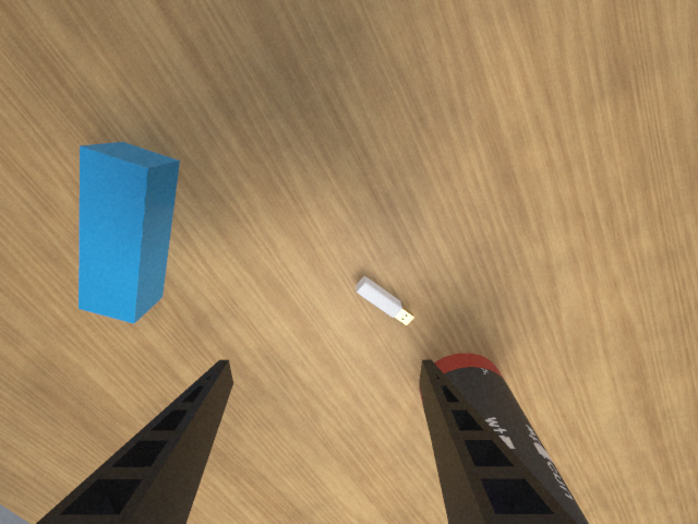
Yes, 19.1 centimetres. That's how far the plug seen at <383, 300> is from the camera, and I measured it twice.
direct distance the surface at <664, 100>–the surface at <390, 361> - 20.2 centimetres.
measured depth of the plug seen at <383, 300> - 19.1 centimetres.
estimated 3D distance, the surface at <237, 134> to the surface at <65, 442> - 28.1 centimetres.
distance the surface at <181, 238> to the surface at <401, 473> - 24.8 centimetres.
